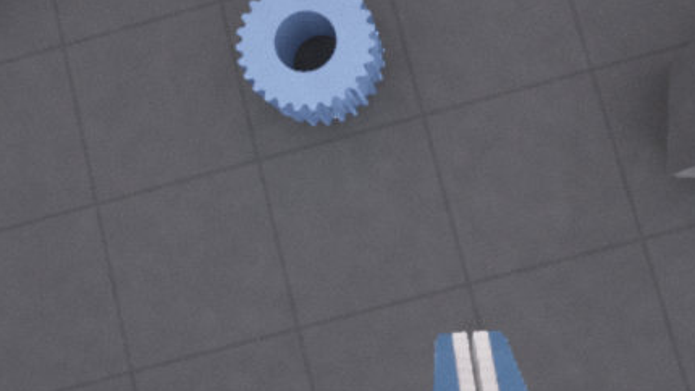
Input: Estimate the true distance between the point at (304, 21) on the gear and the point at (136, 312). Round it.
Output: Approximately 8 cm
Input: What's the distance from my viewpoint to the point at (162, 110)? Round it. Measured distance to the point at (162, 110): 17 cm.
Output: 17 cm
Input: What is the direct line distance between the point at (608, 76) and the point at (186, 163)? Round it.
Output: Approximately 10 cm
